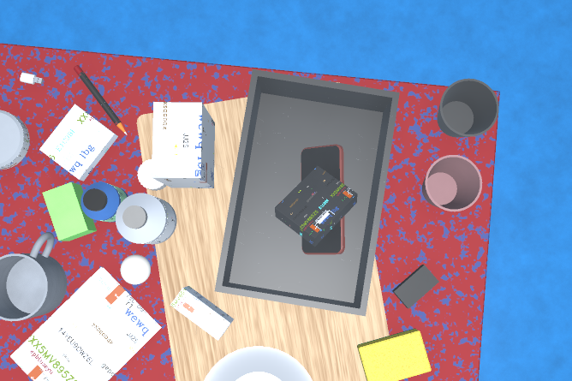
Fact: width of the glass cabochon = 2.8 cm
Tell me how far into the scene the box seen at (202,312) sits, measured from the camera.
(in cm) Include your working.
Physical size ≈ 3.5 cm
Edges: (194, 322), (209, 301)
Size in the image = sqrt((209 - 194)^2 + (322 - 301)^2) = 26 px
Focal length ≈ 820 px
Depth = focal length * physical size / size in the image = 820 * 3.5 / 26 = 110.4 cm
